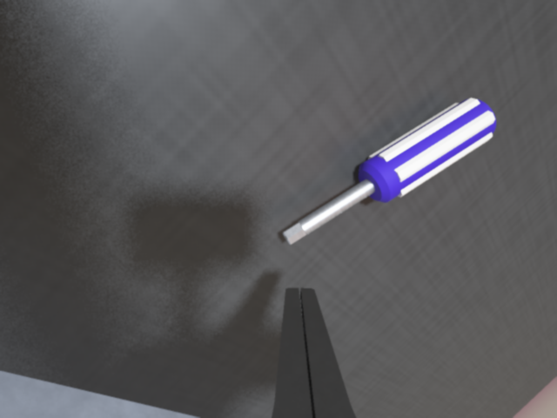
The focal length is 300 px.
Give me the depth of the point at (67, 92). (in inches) 4.2 inches.
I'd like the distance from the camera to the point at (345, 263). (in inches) 7.9 inches.
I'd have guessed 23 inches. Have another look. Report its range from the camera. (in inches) 7.9 inches.
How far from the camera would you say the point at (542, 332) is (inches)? 15.8 inches.
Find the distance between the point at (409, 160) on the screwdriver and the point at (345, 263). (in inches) 3.2 inches.
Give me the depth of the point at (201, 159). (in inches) 5.3 inches.
